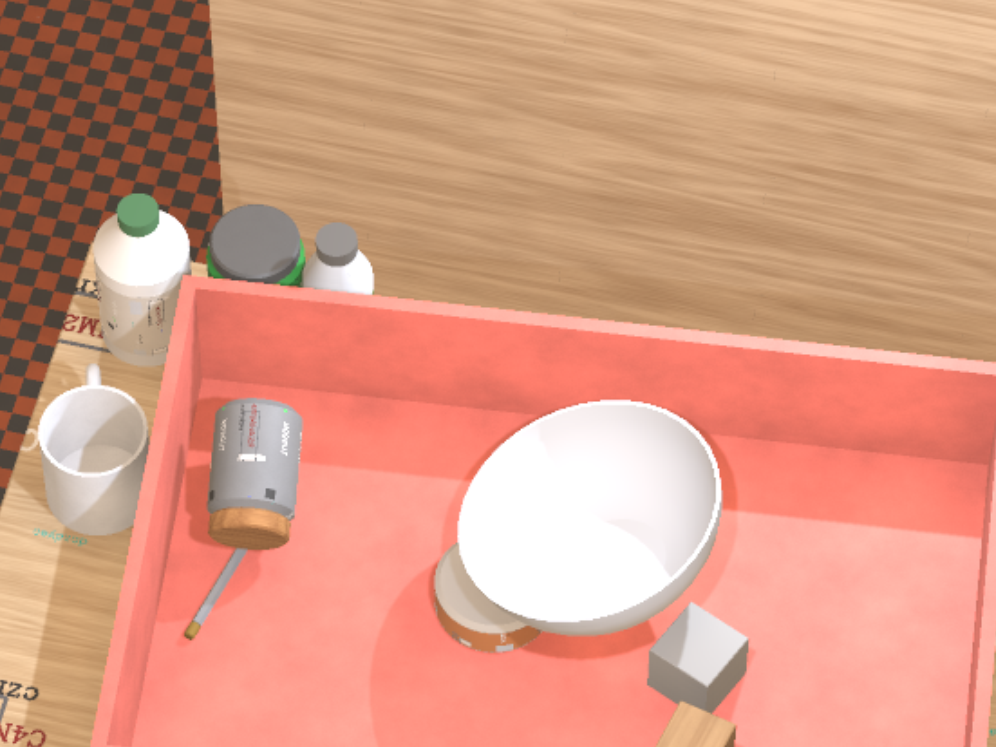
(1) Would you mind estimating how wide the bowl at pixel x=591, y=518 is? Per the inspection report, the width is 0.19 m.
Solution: 0.19 m
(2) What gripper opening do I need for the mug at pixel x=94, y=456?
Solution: about 0.08 m
